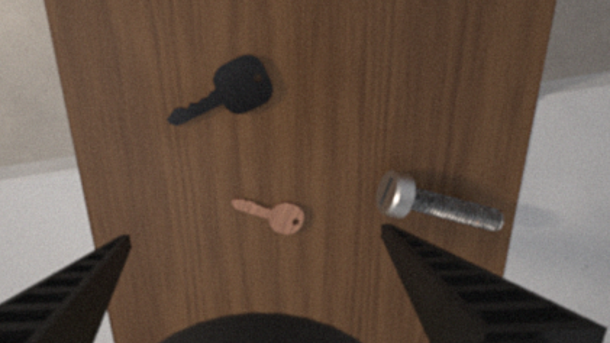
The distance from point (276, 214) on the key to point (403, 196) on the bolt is 2.5 inches.
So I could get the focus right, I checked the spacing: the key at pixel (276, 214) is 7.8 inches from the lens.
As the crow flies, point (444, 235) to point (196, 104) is 6 inches.
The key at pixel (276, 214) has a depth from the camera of 7.8 inches.
